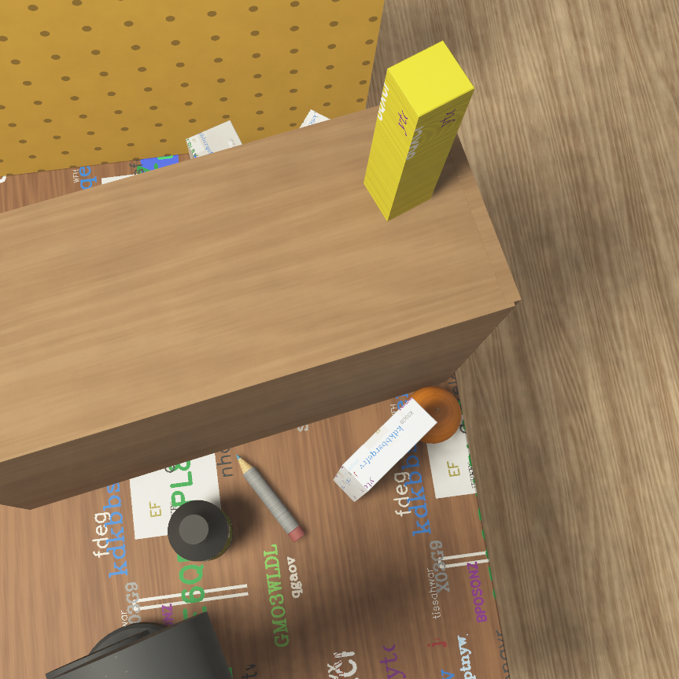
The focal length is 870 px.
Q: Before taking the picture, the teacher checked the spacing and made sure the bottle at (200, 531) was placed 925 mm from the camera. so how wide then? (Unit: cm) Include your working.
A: Distance ≈ 92.5 cm, as given
Edges: (167, 531), (232, 531)
Span in pixels = 232 − 167 = 65 px
Actual span = distance × span in pixels / focal length = 92.5 × 65 / 870 = 6.9 cm
